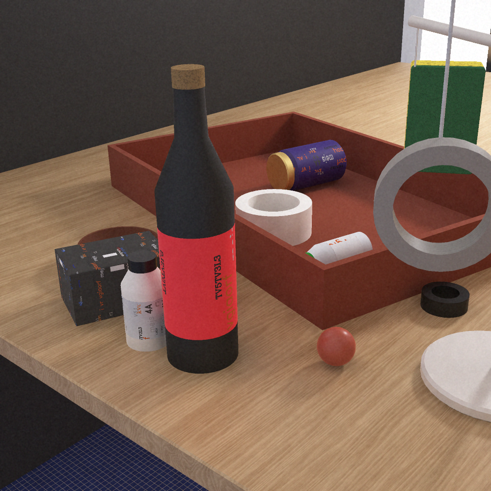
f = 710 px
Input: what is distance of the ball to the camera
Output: 70.6 cm
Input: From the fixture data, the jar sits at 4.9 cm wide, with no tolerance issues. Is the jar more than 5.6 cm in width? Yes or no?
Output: no
